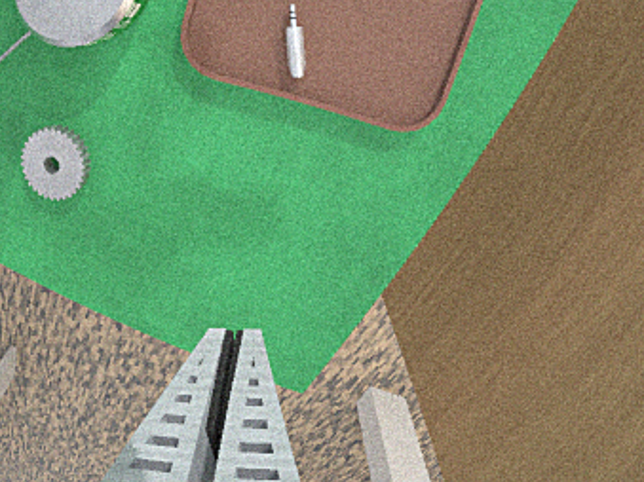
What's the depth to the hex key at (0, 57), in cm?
21.9
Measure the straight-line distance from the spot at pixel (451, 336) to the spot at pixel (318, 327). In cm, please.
21.5
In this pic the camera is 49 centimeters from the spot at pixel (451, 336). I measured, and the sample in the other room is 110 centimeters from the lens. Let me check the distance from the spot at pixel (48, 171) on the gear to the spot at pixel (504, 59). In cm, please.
31.9
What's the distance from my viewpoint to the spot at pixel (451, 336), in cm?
49
